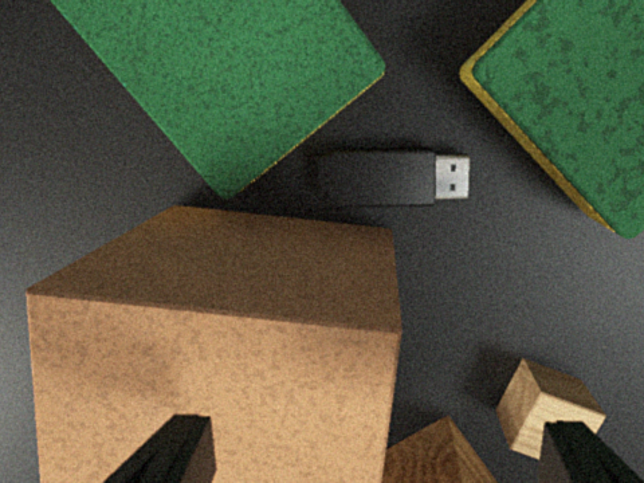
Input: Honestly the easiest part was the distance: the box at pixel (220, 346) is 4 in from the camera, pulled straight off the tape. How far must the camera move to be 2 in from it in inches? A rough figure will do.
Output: 2
